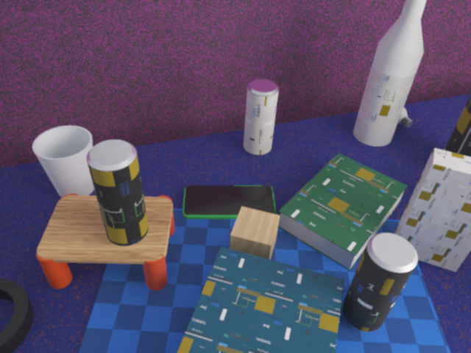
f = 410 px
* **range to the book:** 61 centimetres
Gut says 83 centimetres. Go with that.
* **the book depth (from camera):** 61 centimetres
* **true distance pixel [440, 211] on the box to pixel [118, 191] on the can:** 40 centimetres
